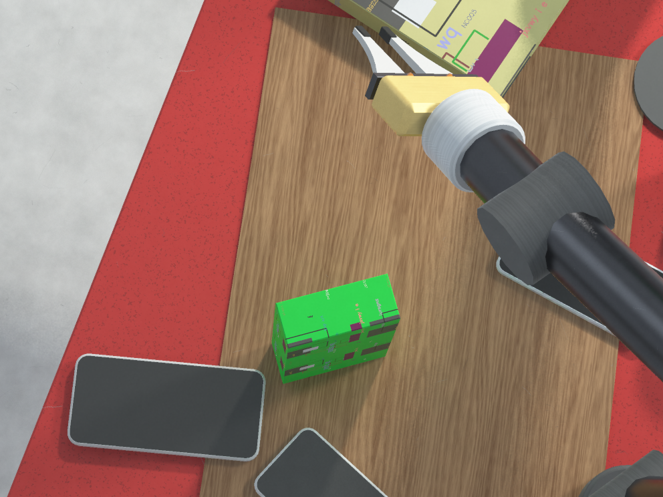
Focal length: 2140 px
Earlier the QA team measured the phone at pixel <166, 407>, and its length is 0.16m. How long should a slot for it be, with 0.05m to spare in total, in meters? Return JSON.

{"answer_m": 0.21}

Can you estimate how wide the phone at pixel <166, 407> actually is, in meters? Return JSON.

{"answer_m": 0.08}

